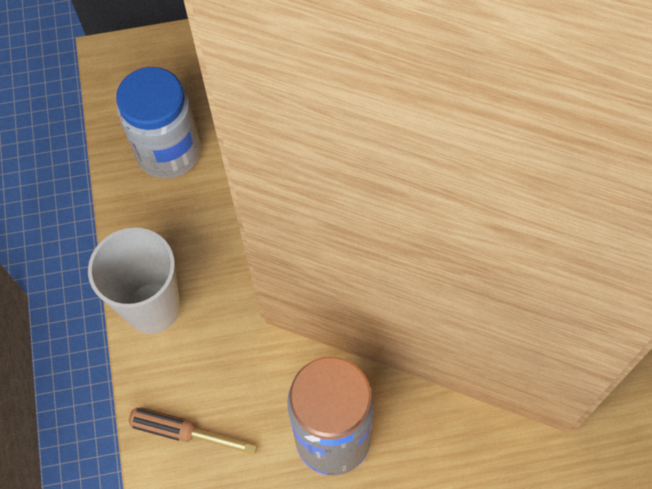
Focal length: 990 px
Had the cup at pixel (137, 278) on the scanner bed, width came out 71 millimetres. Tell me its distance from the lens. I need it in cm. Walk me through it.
True span ≈ 7.1 cm (your figure)
Edge pixels: (113, 308), (169, 246)
Span in the image = √((169 - 113)² + (308 - 246)²) = 84 px
Depth = focal length × true span / span in the image = 990 × 7.1 / 84 = 83.7 cm
